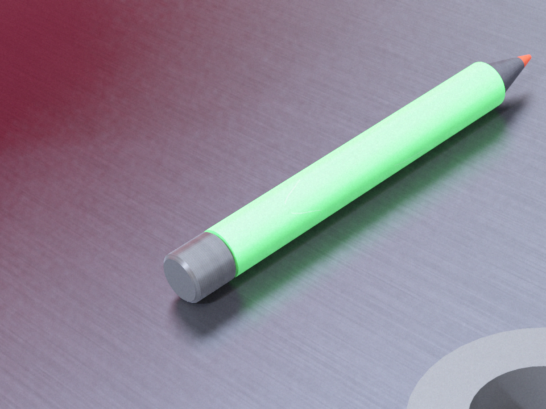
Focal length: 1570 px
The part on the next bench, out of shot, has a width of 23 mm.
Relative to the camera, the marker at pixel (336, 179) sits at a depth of 440 mm.
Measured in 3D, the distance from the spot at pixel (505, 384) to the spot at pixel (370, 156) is 111 mm.
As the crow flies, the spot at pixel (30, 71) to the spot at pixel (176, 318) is 161 mm.
